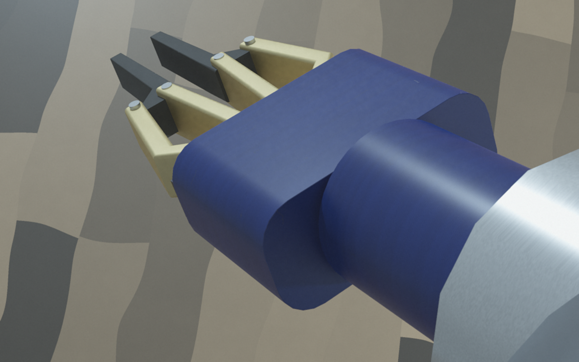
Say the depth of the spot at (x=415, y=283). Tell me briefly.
The z-distance from the camera to the spot at (x=415, y=283) is 288 millimetres.
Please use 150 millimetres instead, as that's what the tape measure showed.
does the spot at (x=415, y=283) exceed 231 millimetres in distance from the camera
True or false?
False.
